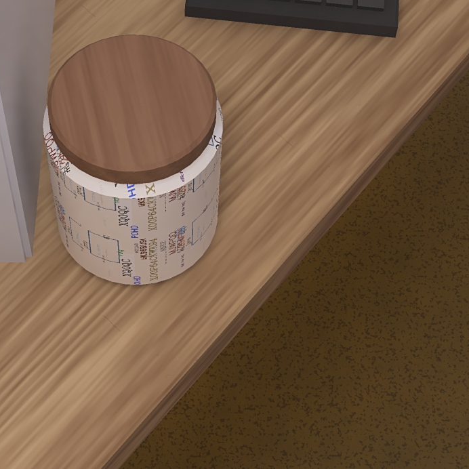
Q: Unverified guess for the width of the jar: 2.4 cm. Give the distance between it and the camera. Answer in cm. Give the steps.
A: Physical span ≈ 8.4 cm
Endpoints: (47, 159), (220, 159)
Apparent span = 220 − 47 = 173 px
Focal length ≈ 1240 px
Distance from the camera = focal length × physical span ÷ apparent span = 1240 × 8.4 ÷ 173 = 60.2 cm
